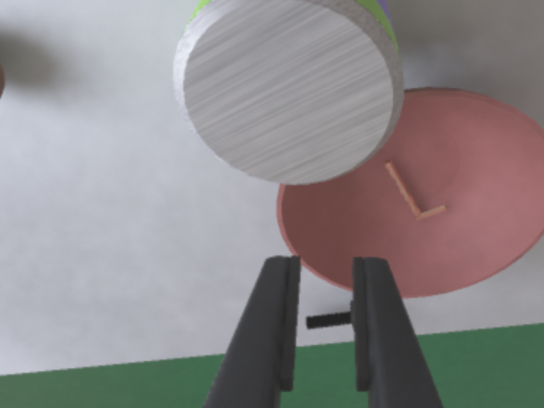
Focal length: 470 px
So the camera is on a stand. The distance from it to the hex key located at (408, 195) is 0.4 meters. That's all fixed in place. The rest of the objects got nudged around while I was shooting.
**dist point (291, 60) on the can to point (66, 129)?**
about 0.274 meters

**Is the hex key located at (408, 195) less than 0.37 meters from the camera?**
no

